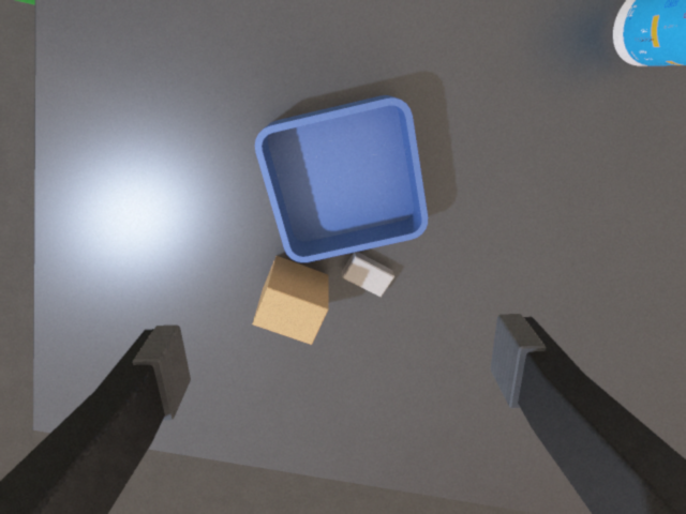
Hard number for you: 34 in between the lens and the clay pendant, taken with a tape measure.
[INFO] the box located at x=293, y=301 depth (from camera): 16.6 in
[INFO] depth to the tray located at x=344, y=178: 17.9 in
